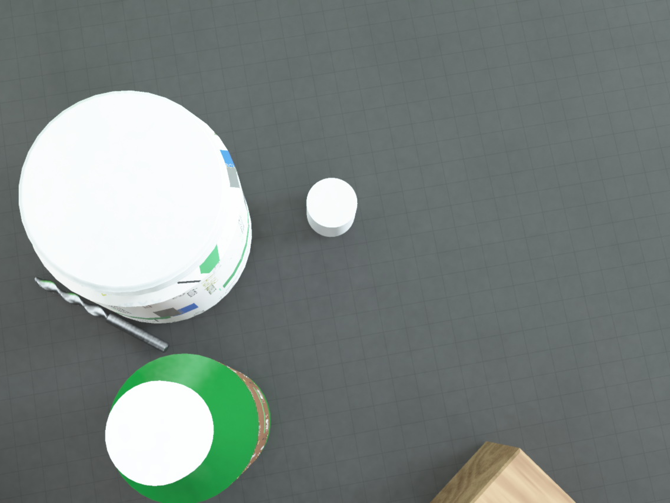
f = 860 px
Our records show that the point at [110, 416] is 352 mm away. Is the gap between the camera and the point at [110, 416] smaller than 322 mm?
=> No.
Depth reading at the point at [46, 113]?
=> 611 mm.
